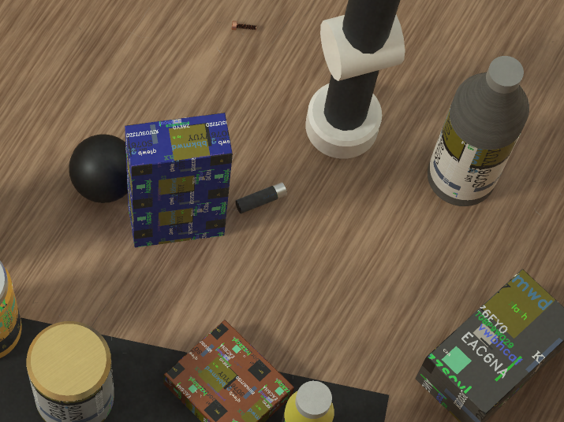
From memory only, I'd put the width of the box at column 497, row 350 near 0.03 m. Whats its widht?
0.08 m, roughly.
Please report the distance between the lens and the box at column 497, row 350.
1.4 m from the camera.
